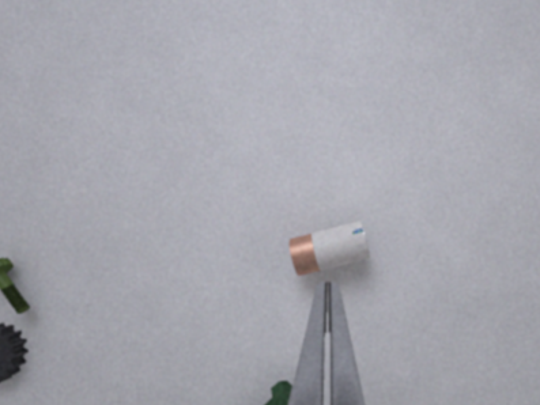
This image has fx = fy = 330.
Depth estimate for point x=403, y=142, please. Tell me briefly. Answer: Roughly 9in from the viewpoint.
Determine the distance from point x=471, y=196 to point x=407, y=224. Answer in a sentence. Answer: I'd say 2in.
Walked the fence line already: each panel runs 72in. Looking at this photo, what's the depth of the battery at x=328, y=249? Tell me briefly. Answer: Depth: 8in.
